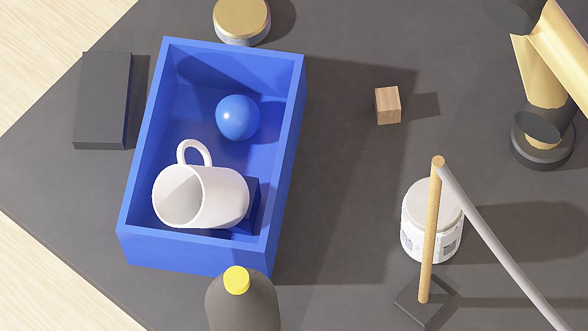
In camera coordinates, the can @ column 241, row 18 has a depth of 2.17 metres.
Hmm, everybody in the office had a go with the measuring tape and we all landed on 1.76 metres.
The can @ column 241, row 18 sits 1.76 metres from the camera.
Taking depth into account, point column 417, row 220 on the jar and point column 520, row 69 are 0.19 metres apart.
